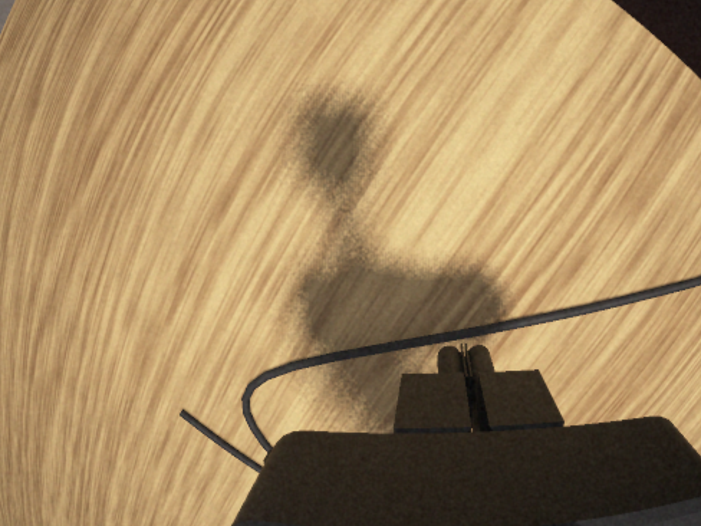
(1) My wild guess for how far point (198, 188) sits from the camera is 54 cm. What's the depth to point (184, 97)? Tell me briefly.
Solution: Looks like 23.3 cm.
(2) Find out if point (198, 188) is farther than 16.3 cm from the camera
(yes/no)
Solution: yes
